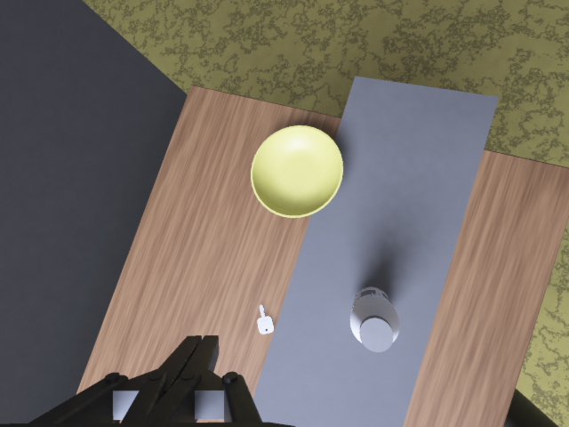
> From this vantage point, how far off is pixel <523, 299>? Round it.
around 38 cm
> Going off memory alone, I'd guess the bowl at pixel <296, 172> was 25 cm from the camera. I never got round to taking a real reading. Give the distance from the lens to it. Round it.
around 48 cm
